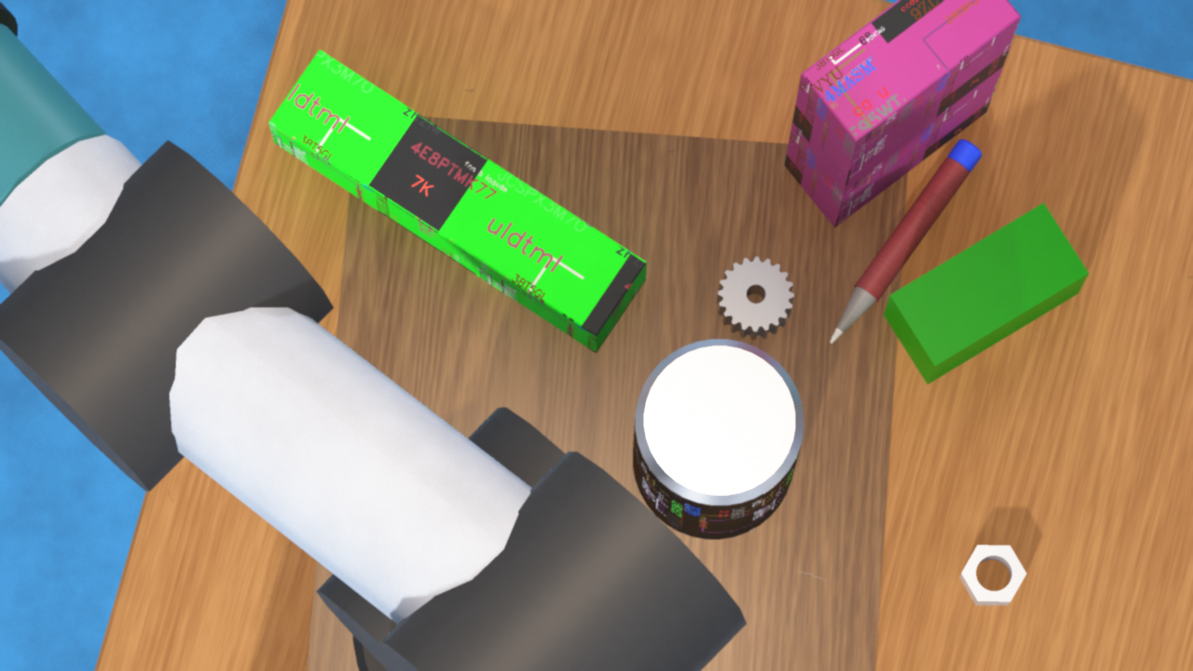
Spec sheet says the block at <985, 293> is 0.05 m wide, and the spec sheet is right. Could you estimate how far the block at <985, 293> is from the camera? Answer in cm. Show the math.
Physical span = 5.0 cm (your figure)
Edge pixels: (961, 252), (1010, 334)
Span in the image = sqrt((1010 - 961)^2 + (334 - 252)^2) = 96 px
Focal length: about 4630 px
Depth = focal length * physical span / span in the image = 4630 * 5.0 / 96 = 241.1 cm
